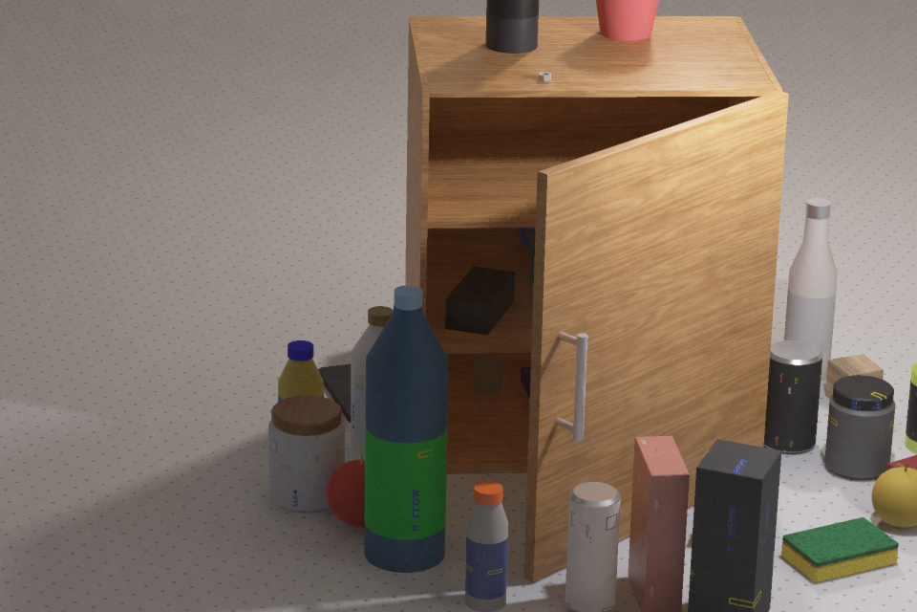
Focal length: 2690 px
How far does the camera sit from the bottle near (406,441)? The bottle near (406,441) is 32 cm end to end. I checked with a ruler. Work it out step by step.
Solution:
Physical size ≈ 32.0 cm (your figure)
Edges: (404, 572), (408, 285)
Apparent size = √((408 - 404)² + (572 - 285)²) = 287 px
Distance = focal length × physical size / apparent size = 2690 × 32.0 / 287 = 299.9 cm
